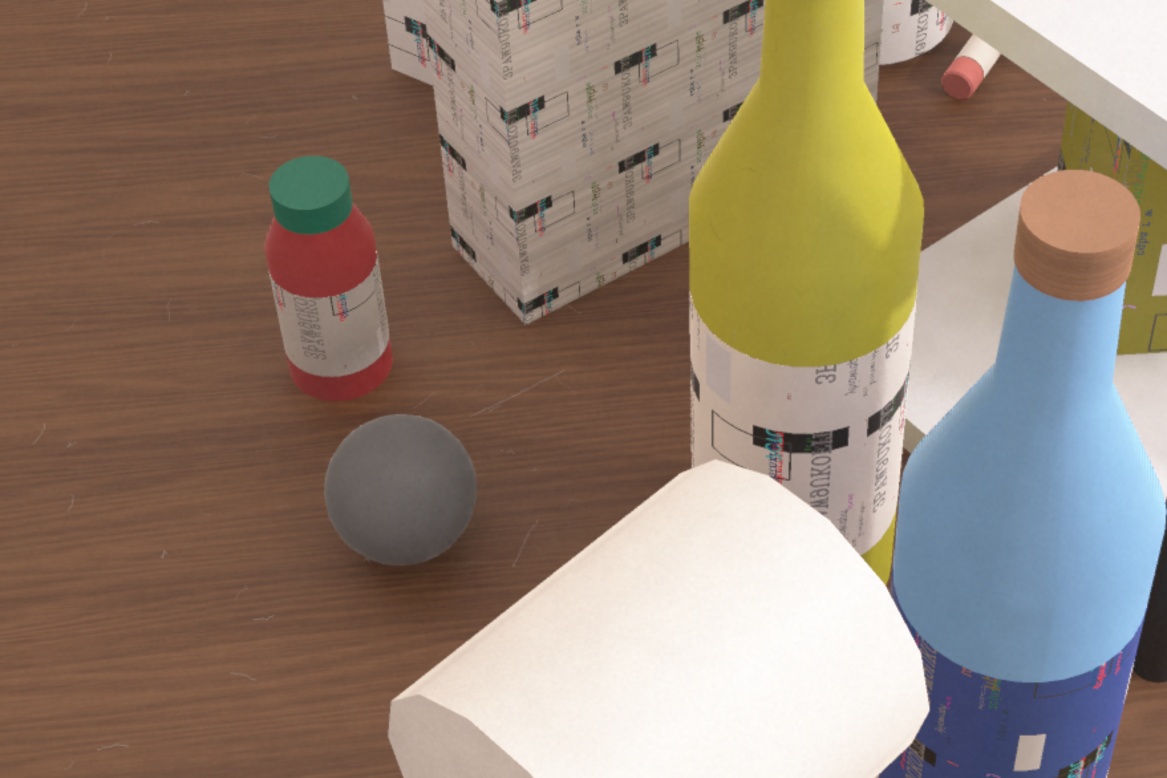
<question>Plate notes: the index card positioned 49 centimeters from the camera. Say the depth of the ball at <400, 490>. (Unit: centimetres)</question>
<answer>82.3 centimeters</answer>
